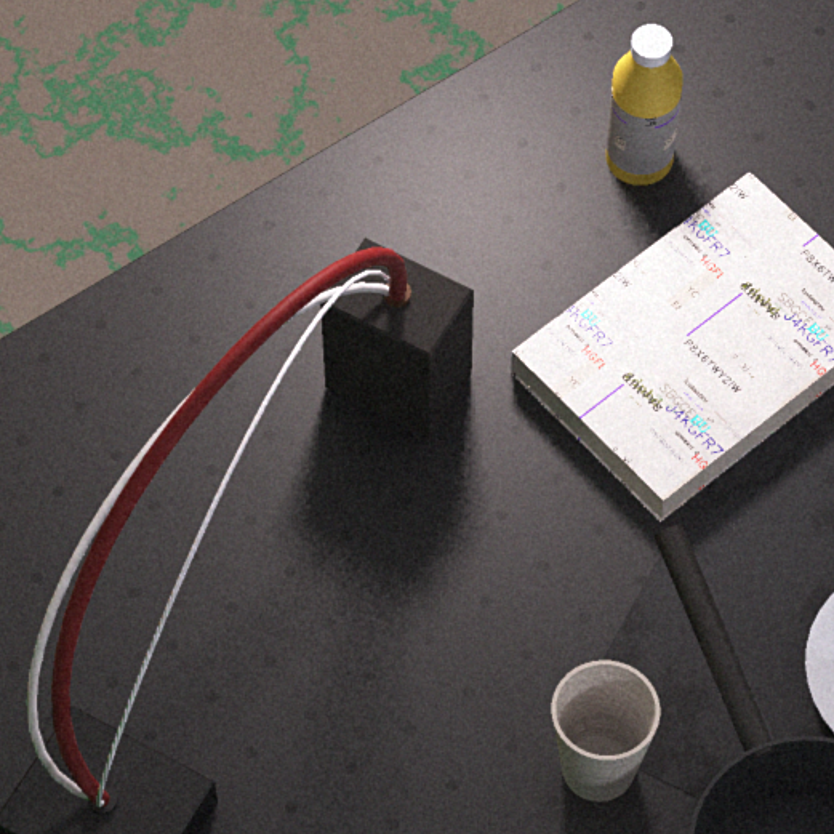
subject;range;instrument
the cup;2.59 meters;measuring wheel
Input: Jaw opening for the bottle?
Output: 0.06 meters
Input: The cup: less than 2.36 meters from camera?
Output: no
